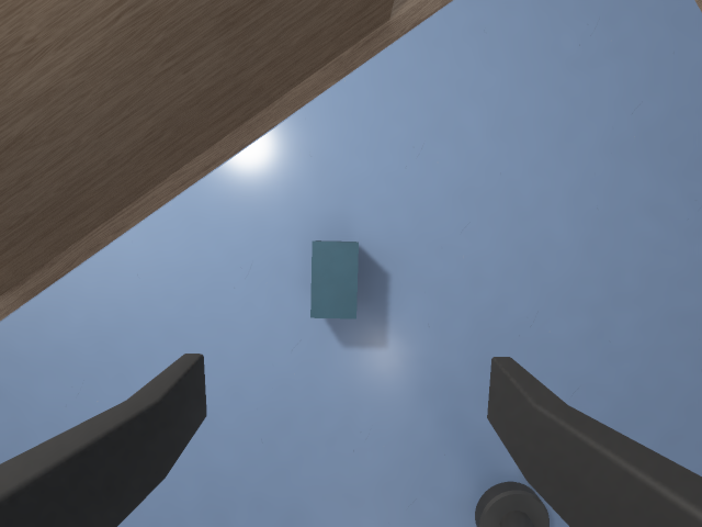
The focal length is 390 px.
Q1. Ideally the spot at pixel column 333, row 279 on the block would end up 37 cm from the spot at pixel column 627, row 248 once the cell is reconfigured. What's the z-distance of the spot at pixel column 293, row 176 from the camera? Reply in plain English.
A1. 46.8 cm from the camera.

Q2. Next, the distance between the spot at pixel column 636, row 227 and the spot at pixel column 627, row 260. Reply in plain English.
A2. ~4.2 cm

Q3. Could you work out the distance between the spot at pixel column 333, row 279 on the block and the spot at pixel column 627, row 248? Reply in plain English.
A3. Straight line: 37.8 cm.

